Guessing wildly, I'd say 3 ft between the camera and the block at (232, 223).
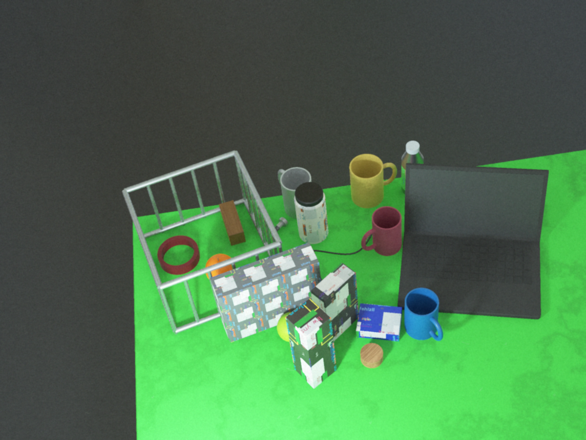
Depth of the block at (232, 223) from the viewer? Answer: about 7.3 ft
